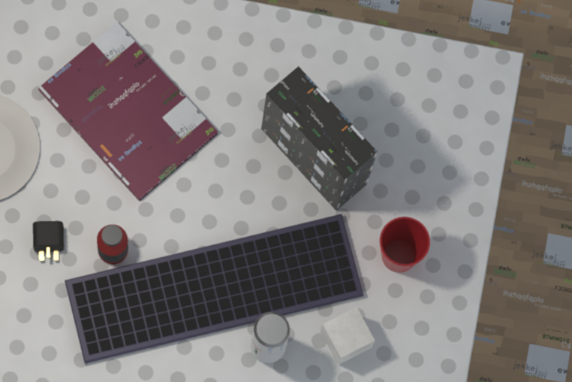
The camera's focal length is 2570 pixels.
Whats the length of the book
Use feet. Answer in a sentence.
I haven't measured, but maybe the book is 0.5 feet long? The span of the book along its longest direction is 0.8 feet.
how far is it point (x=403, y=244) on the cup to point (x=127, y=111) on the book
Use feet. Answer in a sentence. The direct distance between point (x=403, y=244) on the cup and point (x=127, y=111) on the book works out to 1.5 feet.
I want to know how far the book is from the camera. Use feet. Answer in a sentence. In camera coordinates, the book has a depth of 13 feet.
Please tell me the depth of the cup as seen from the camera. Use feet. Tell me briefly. The scene depth at the cup is 12.8 feet.
